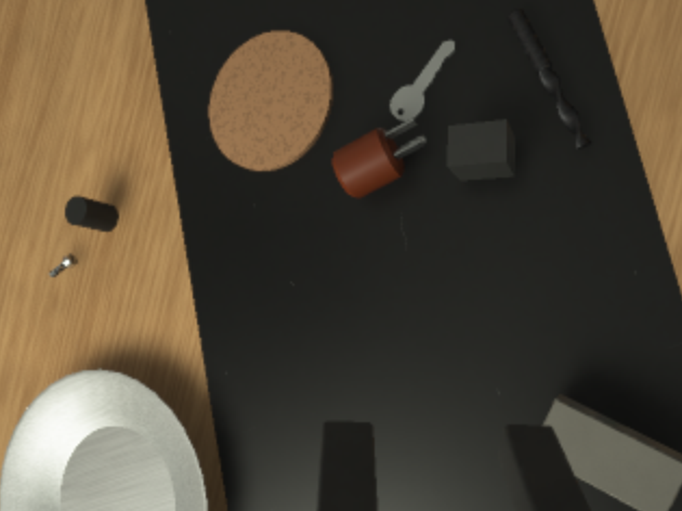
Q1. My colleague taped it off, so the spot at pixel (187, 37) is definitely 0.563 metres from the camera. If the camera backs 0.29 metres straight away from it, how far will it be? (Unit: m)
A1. 0.853

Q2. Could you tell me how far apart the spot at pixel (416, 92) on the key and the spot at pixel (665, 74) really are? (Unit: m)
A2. 0.167

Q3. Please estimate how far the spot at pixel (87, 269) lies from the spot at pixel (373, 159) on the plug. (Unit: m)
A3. 0.319

